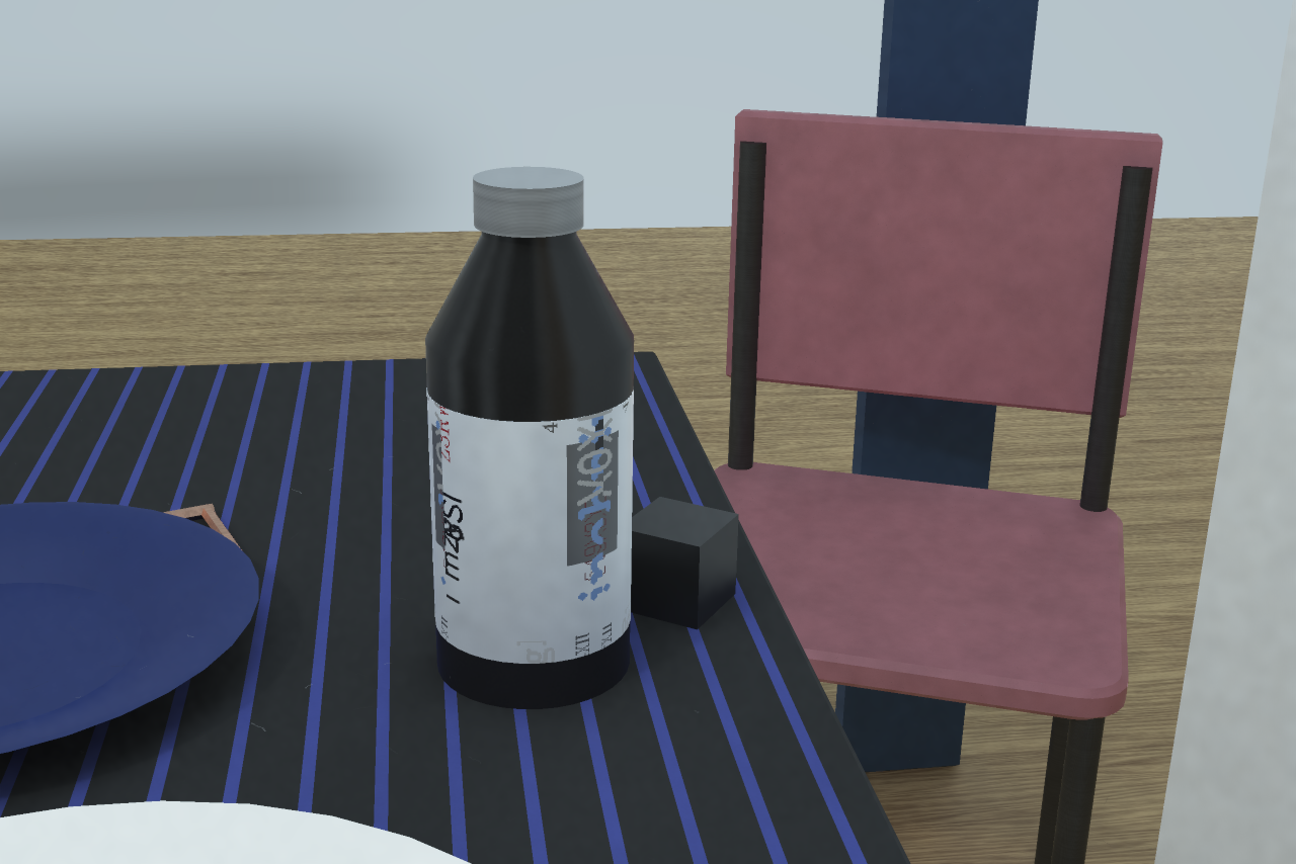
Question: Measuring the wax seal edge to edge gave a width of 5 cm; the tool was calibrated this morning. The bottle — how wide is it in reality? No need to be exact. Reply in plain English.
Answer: Close to 6 cm.

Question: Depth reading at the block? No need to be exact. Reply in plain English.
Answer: 48 cm from the camera.

